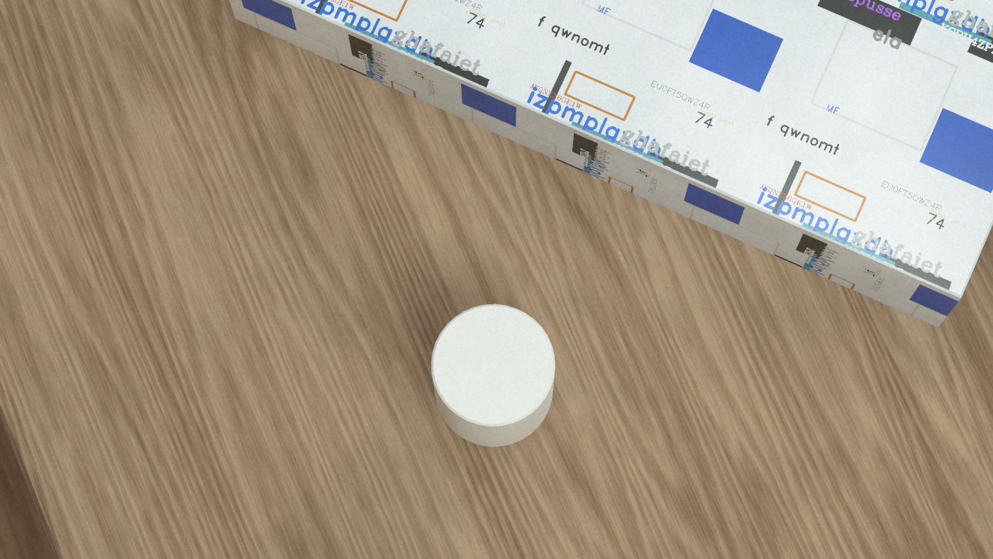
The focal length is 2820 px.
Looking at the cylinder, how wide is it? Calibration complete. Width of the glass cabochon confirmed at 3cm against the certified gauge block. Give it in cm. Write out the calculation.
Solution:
Depth ≈ 101.4 cm
Edge pixels: (432, 375), (554, 375)
Size in the image = 554 − 432 = 122 px
True size = depth × size in the image ÷ focal length = 101.4 × 122 ÷ 2820 = 4.4 cm
